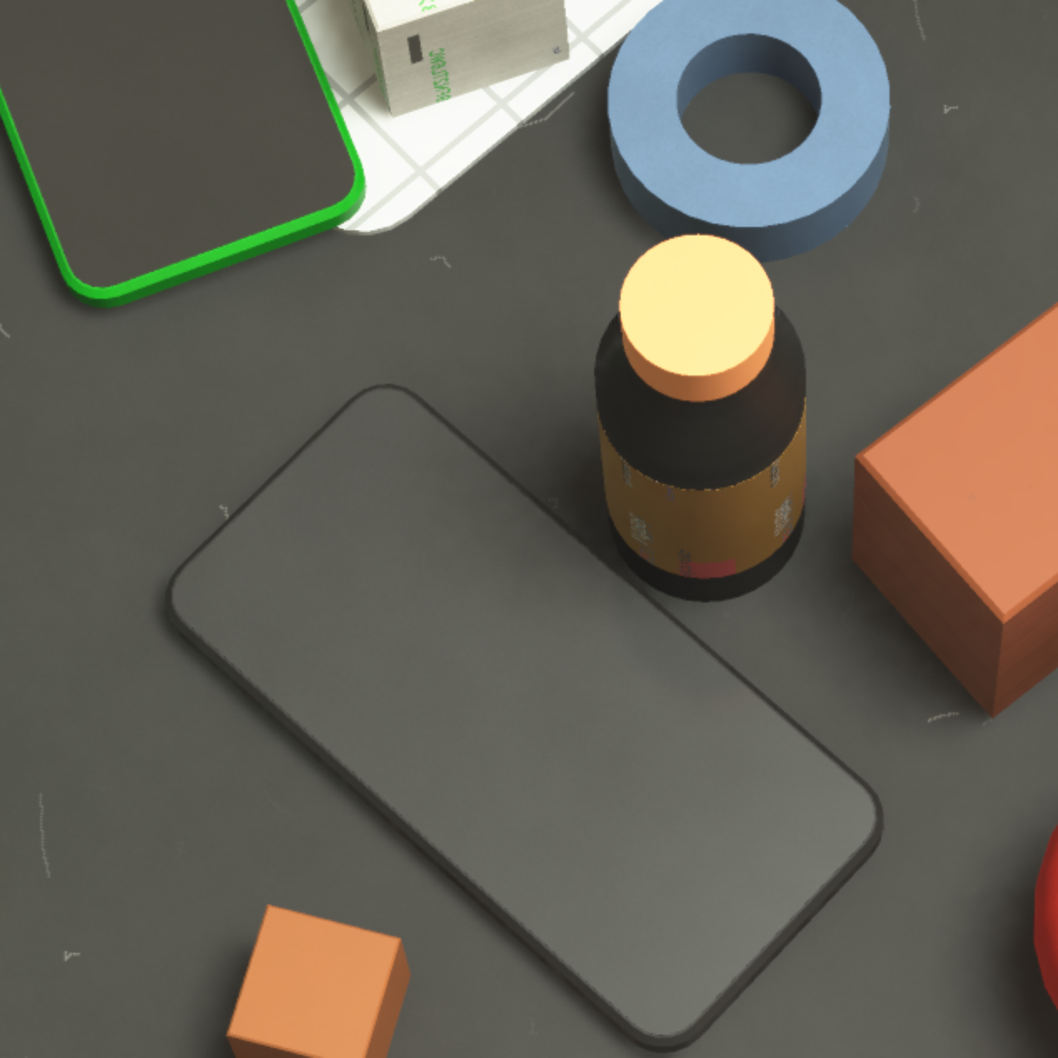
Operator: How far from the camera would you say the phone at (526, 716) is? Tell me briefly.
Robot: Depth: 39.9 inches.
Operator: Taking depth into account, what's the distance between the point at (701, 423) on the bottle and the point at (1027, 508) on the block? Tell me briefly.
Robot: Around 2.8 inches, point to point.
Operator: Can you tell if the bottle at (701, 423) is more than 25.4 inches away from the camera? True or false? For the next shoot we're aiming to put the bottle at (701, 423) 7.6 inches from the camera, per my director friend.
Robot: True
